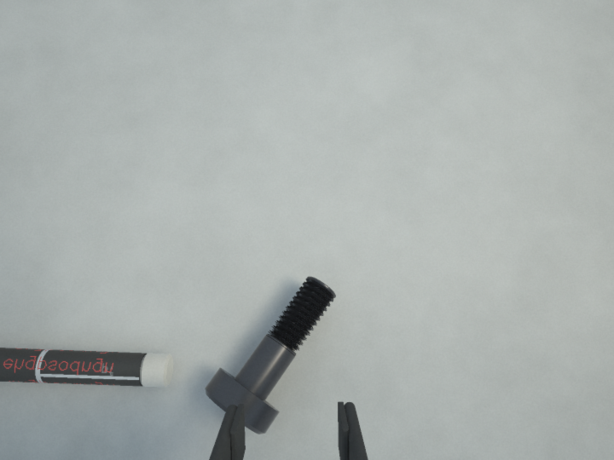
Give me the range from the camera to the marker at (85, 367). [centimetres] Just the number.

19.7

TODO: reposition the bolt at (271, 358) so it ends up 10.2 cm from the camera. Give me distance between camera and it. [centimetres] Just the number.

19.3

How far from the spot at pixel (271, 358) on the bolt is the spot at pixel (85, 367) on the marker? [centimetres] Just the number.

7.7

